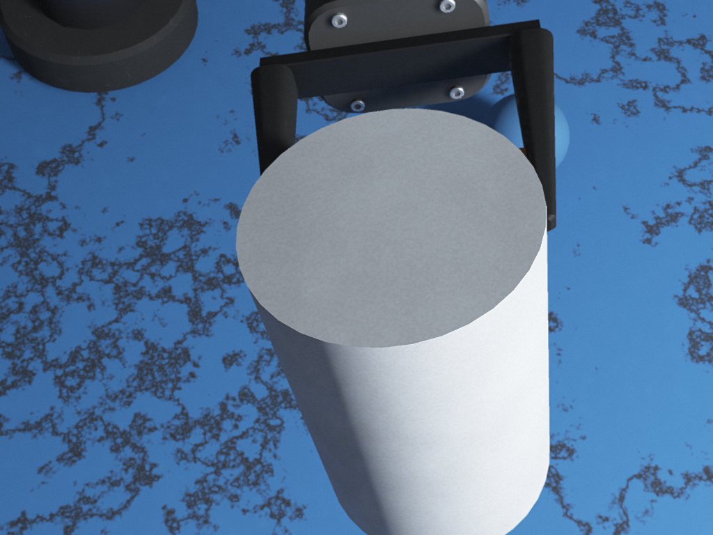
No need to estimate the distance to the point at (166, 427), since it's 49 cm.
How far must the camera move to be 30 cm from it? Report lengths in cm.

19 cm

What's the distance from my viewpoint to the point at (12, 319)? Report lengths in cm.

52.2 cm

